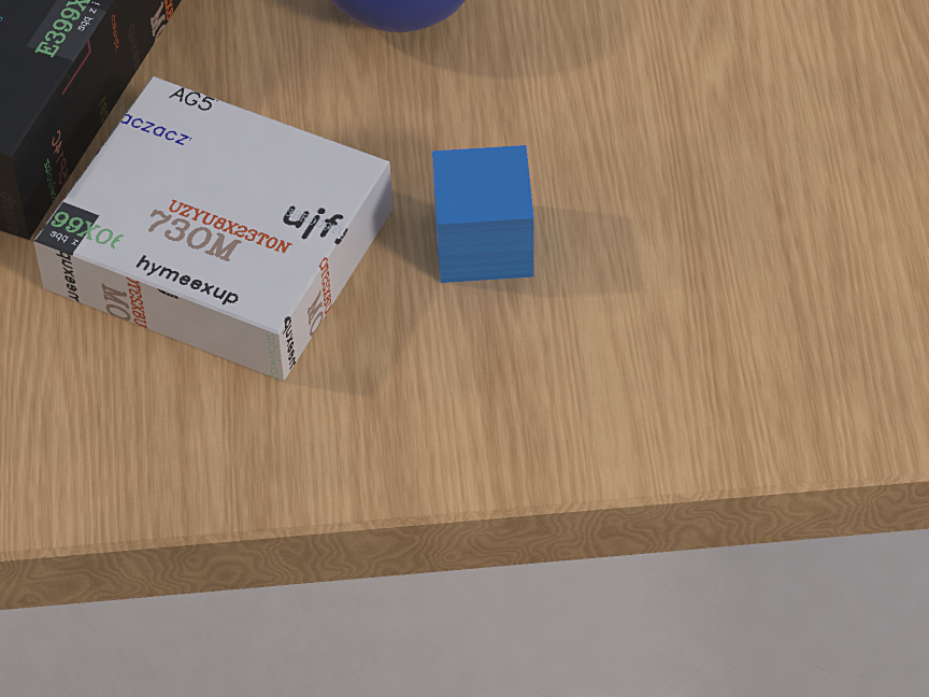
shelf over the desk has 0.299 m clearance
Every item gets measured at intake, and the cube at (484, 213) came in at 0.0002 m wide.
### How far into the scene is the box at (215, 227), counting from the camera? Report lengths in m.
about 0.896 m

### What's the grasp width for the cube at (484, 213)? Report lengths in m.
I think there's been a mix-up: it looks like 0.029 m, not 0.0002 m.

